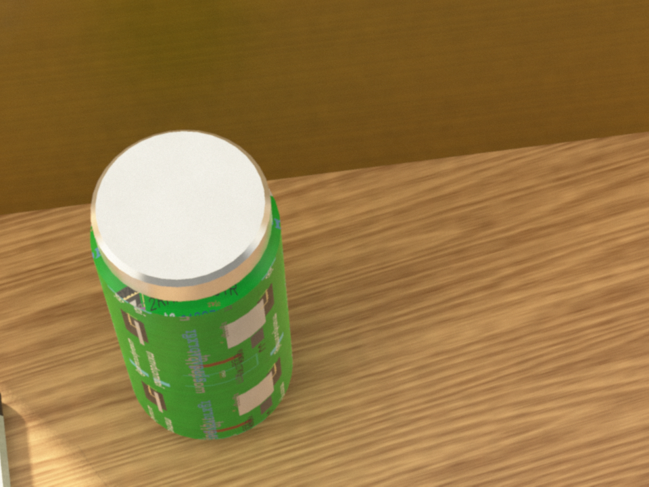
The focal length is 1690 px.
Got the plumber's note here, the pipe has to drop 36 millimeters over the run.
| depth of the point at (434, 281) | 744 millimeters |
